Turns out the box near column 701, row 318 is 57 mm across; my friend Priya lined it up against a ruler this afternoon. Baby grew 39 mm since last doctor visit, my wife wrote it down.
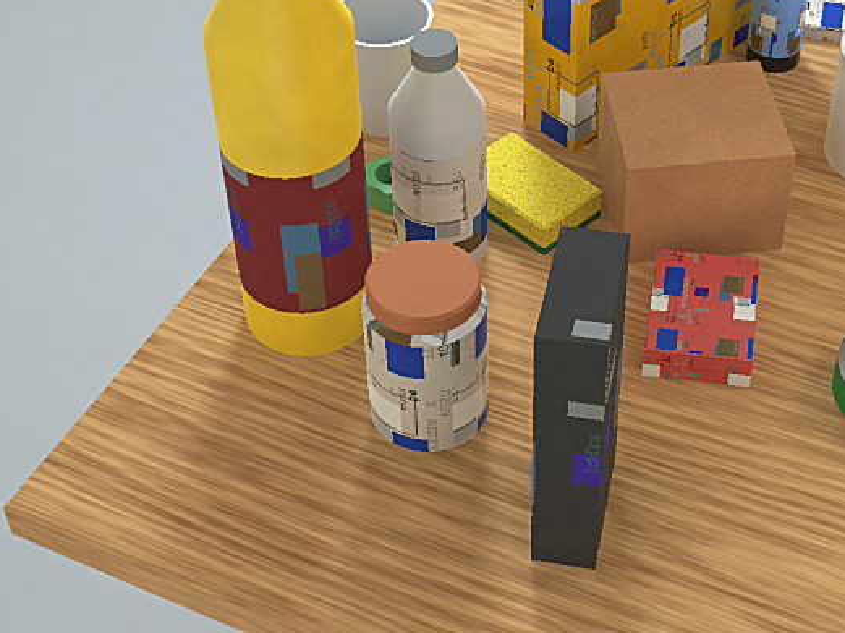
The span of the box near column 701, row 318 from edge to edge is 57 mm.
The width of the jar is 60 mm.
